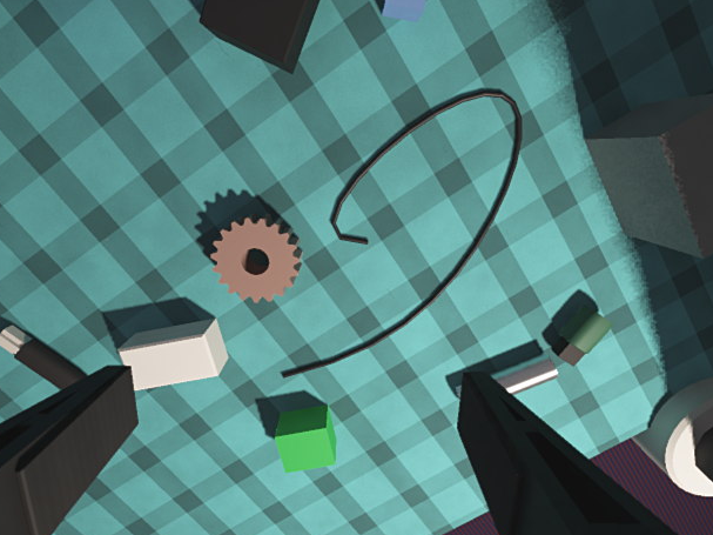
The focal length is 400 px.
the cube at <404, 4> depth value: 20 centimeters.
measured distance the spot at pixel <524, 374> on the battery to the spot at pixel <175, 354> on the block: 22 centimeters.
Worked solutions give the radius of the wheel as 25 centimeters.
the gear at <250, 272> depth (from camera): 24 centimeters.
